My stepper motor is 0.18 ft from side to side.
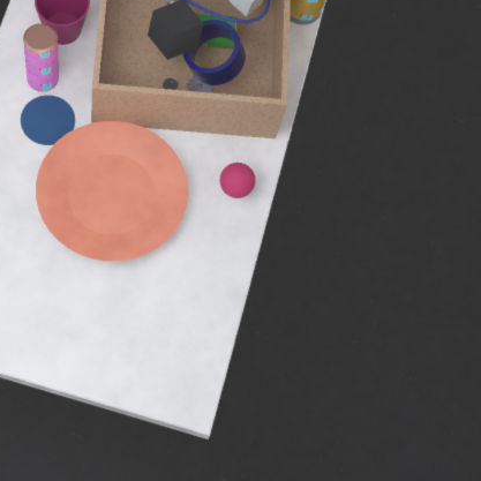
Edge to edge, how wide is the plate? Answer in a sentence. For the plate, the width is 0.8 ft.
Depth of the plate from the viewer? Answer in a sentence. The camera sees the plate at a depth of 6.1 ft.
